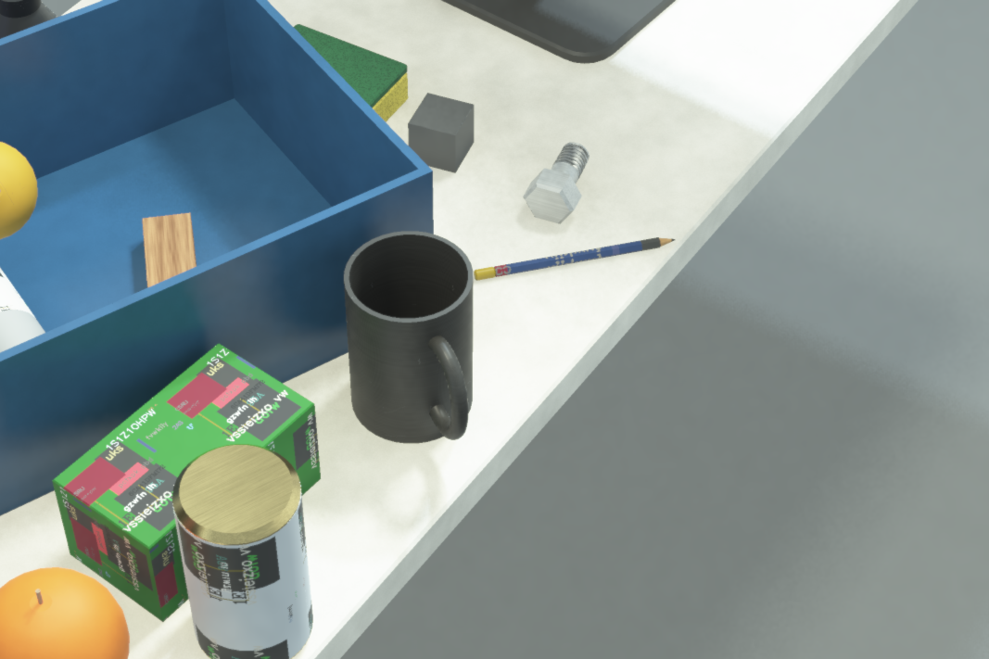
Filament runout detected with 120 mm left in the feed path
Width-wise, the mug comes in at 72 mm.
